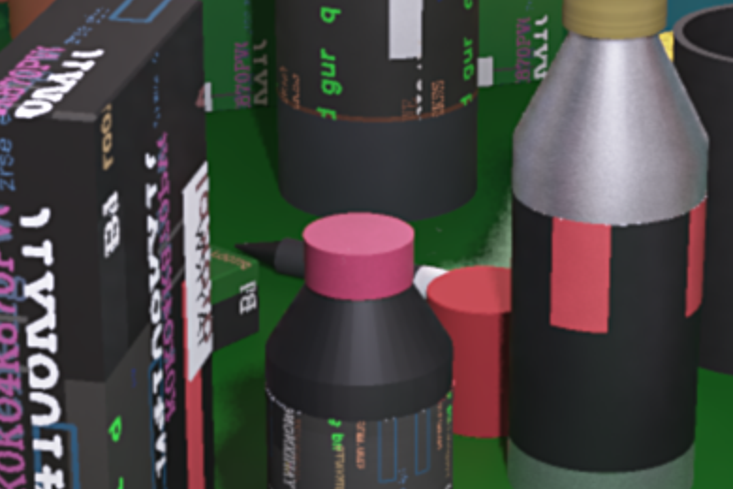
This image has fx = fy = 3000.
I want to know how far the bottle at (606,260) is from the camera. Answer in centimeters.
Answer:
86.3cm
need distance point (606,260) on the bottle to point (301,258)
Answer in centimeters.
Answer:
21.4cm
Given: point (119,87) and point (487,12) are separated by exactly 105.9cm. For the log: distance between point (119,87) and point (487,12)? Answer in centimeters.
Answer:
105.9cm
